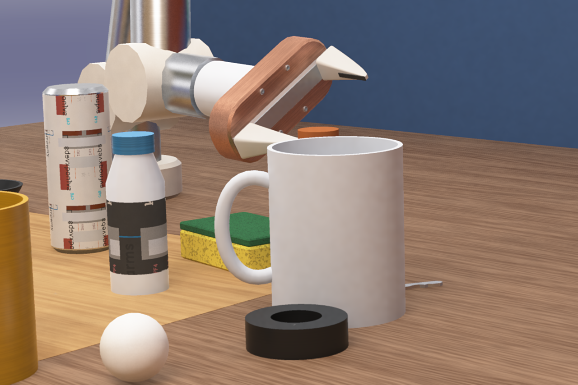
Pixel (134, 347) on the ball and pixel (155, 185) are 245 millimetres apart.
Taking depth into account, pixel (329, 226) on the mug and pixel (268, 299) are 118 millimetres apart.
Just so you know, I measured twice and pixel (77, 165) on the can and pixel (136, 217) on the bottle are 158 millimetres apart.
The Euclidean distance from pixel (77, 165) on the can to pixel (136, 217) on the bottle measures 158 millimetres.
